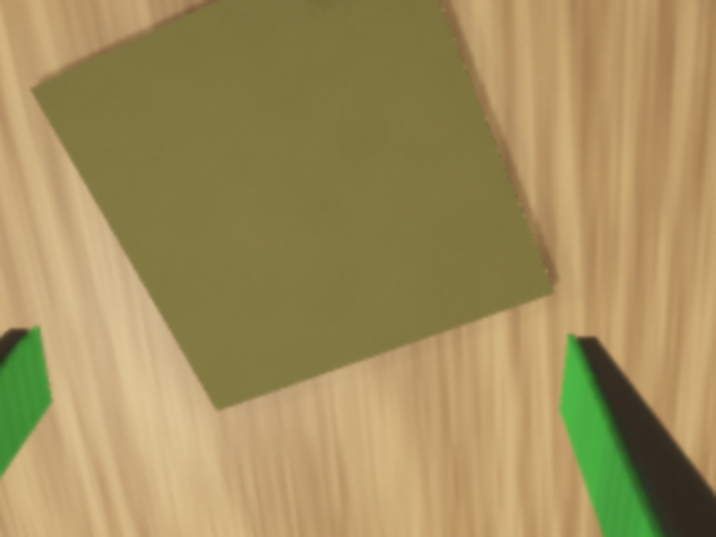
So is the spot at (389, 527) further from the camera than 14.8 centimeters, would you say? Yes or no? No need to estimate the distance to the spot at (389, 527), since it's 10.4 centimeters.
no
